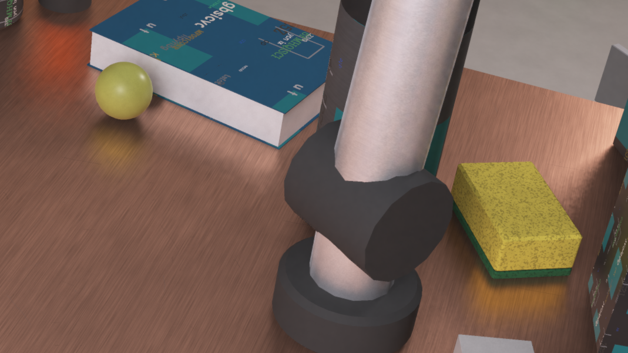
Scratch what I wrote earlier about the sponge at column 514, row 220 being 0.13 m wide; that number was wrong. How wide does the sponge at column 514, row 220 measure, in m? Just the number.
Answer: 0.066
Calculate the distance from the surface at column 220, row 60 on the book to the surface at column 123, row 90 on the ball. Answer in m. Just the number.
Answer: 0.092
